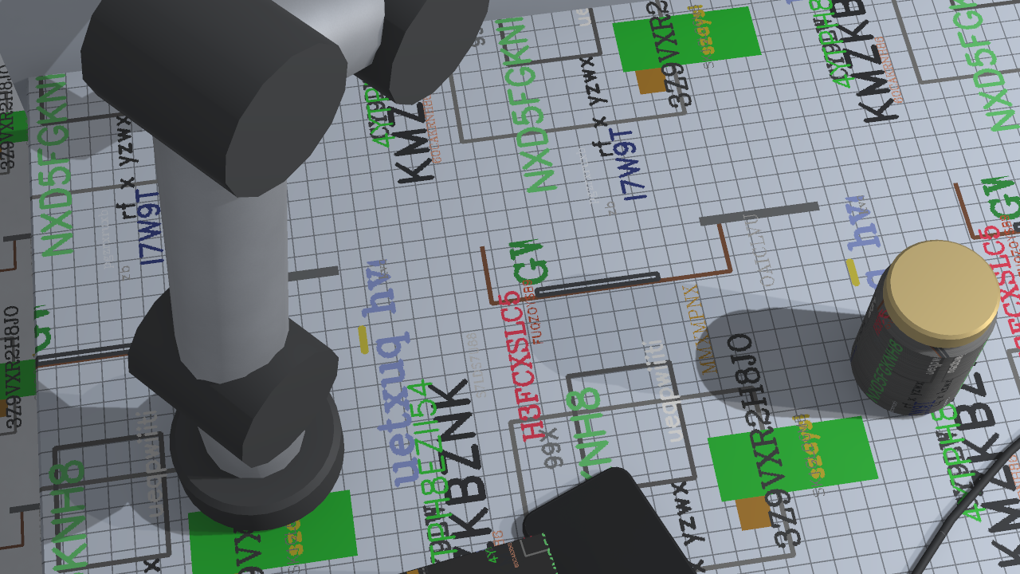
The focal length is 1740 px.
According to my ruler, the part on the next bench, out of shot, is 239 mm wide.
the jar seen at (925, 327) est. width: 70 mm
